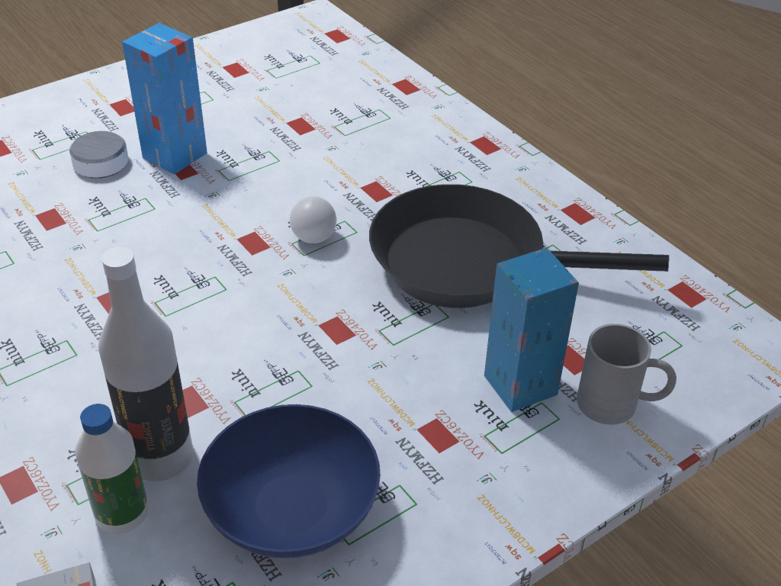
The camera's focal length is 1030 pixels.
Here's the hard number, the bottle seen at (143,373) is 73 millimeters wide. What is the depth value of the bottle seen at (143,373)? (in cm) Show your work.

Real size = 7.3 cm (your figure)
Edge pixels: (104, 372), (175, 354)
Size in the image = √((175 − 104)² + (372 − 354)²) = 73 px
Depth = focal length × real size ÷ size in the image = 1030 × 7.3 ÷ 73 = 103.0 cm
